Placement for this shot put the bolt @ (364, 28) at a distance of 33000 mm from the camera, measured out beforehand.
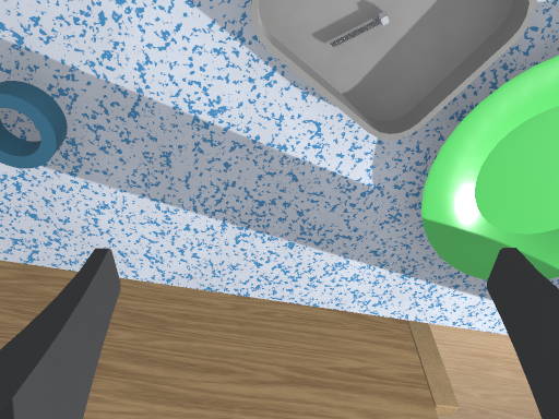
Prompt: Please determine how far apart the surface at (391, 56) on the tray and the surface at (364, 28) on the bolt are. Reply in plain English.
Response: Looks like 26 mm.

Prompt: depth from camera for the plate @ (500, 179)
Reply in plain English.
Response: The plate @ (500, 179) sits about 310 mm away.

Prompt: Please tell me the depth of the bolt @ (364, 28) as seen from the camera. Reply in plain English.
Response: About 241 mm, going by the photo. Is 33000 mm a typo?

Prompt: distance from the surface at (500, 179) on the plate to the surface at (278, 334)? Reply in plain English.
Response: Estimated: 460 mm.

